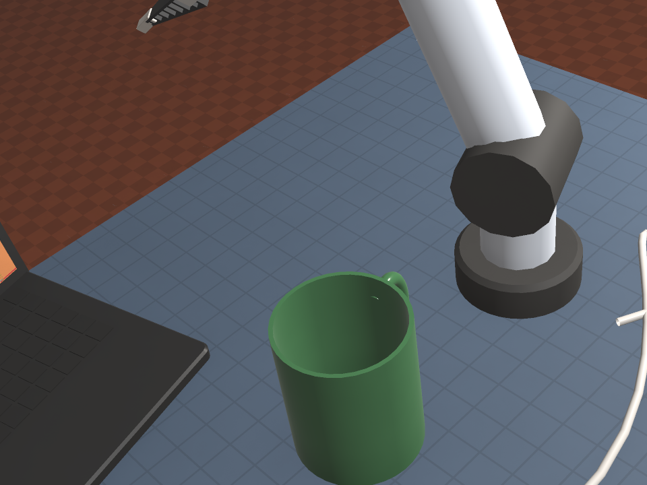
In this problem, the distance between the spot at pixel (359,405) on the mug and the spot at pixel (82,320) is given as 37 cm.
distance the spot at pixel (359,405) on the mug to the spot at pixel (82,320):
37 cm
